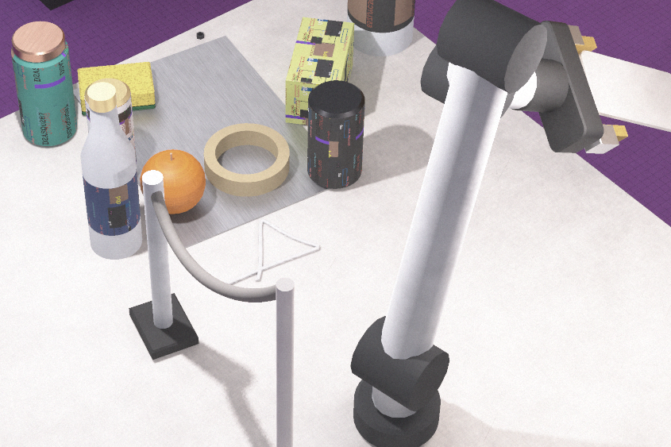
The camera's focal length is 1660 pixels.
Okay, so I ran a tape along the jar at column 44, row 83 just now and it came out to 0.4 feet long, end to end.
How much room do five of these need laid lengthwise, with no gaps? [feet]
2 feet
